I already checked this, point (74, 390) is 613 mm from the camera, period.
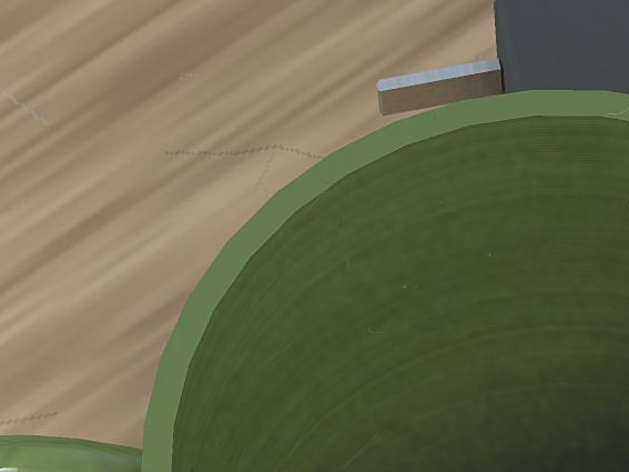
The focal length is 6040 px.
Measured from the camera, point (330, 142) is 624 mm away.
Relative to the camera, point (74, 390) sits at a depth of 613 mm.
